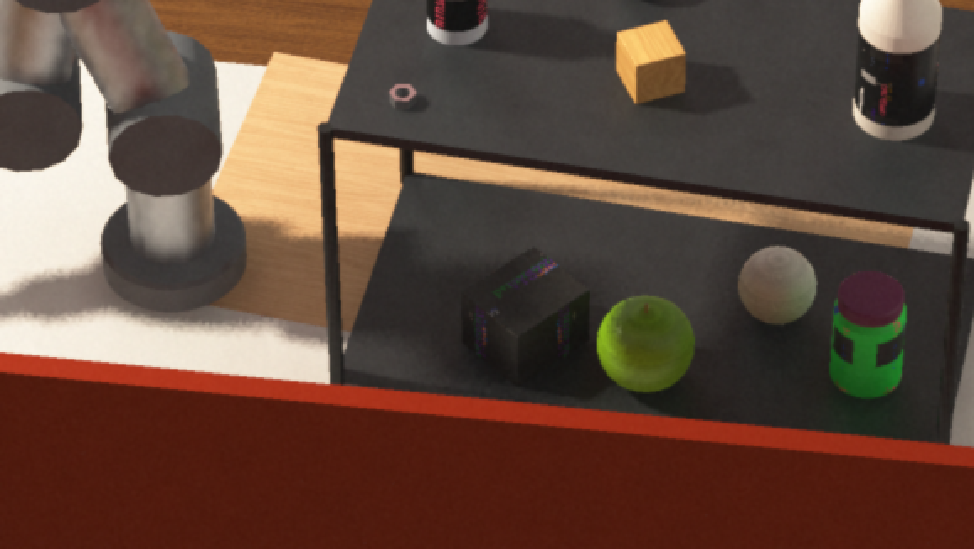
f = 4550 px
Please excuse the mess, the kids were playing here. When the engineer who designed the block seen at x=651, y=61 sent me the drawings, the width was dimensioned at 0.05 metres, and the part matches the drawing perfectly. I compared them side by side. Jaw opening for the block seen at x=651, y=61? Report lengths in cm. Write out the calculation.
Real size ~ 5.0 cm, as given
So the width is 5.0 cm.
